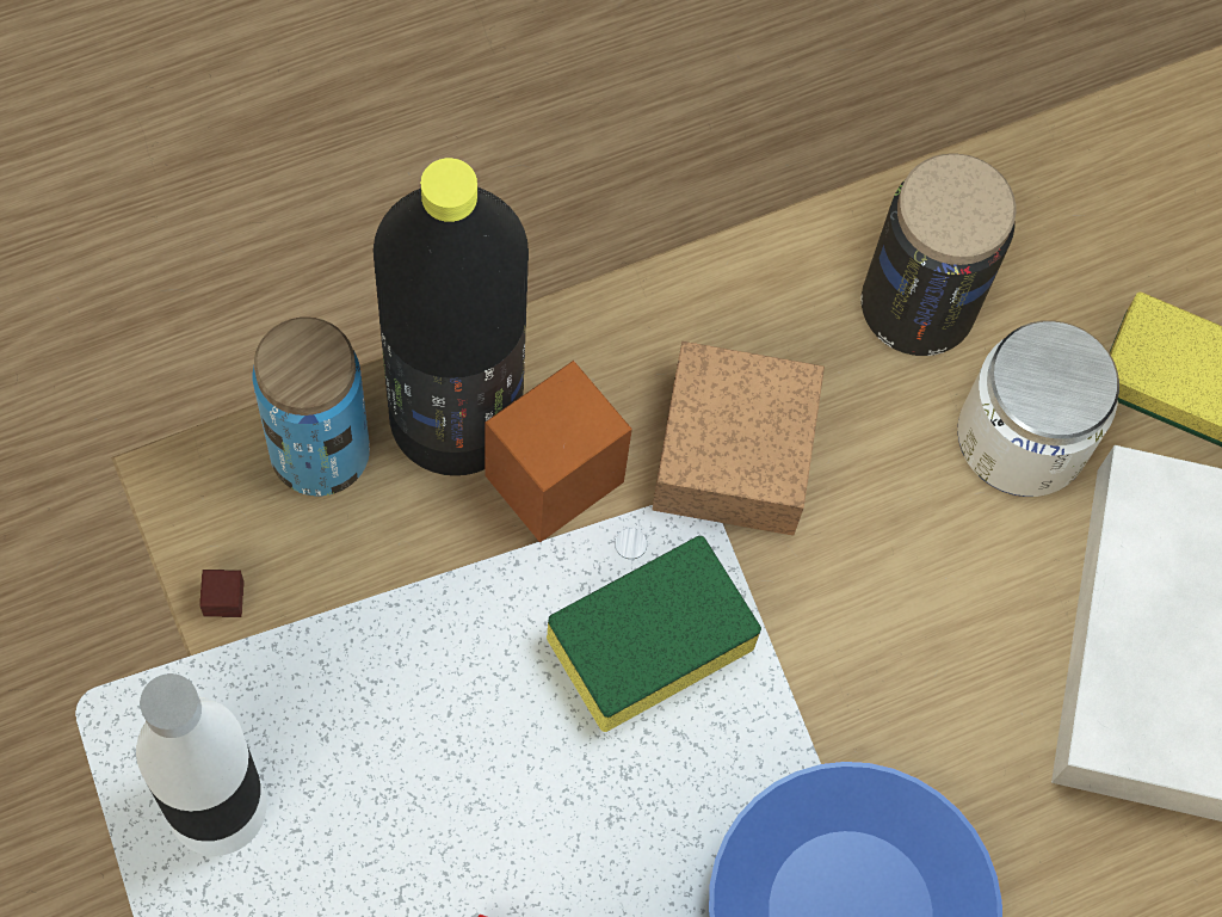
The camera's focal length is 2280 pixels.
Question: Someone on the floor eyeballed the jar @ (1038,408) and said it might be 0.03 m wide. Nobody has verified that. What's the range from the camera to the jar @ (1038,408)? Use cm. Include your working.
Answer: Physical size: about 8.6 cm
Endpoints: (976, 377), (1100, 439)
Size in pixels = sqrt((1100 - 976)^2 + (439 - 377)^2) = 139 px
Distance from the camera = focal length * physical size / size in pixels = 2280 * 8.6 / 139 = 141.1 cm
